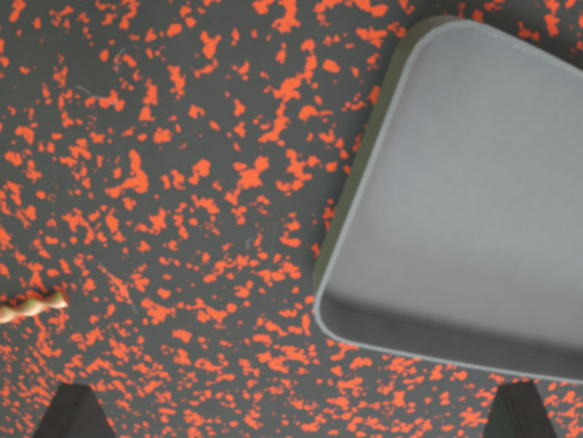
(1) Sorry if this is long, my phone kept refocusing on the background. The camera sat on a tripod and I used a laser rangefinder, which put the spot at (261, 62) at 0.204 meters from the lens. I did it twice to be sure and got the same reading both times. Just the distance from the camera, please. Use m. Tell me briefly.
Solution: It's 0.204 meters.
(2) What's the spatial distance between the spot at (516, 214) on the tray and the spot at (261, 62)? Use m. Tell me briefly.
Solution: It comes to 0.151 meters.
